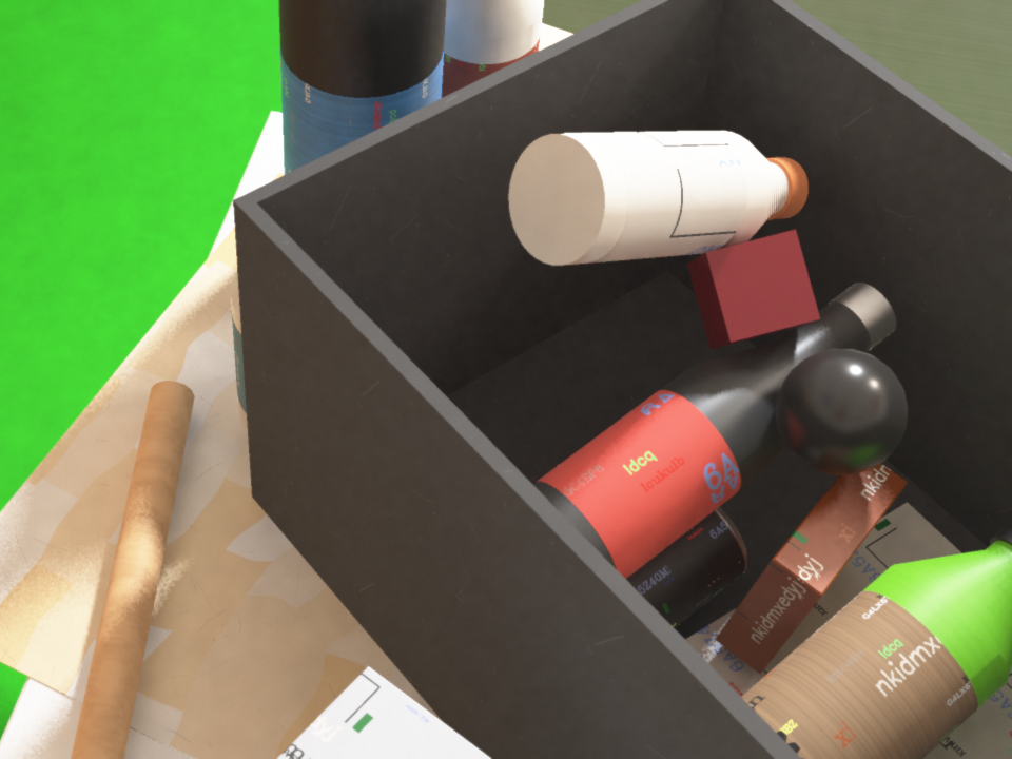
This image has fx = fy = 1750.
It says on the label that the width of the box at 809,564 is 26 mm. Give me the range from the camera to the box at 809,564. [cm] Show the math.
True span = 2.6 cm (your figure)
Edge pixels: (786, 542), (834, 578)
Apparent span = sqrt((834 - 786)**2 + (578 - 542)**2) = 60 px
Depth = focal length * true span / apparent span = 1750 * 2.6 / 60 = 75.8 cm
